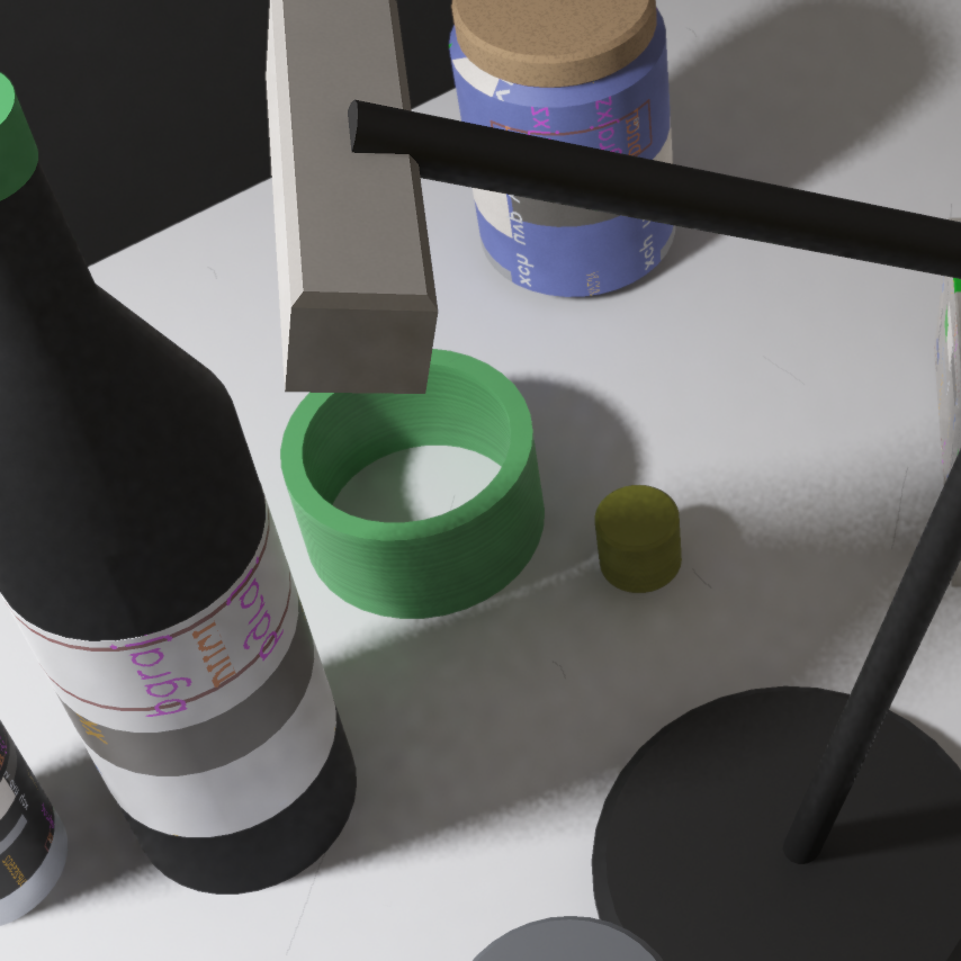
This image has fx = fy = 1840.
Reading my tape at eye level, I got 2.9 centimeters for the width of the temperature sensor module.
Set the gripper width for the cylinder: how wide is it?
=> Somewhere near 3 centimeters.
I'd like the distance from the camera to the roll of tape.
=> It's roughly 65 centimeters from the lens.
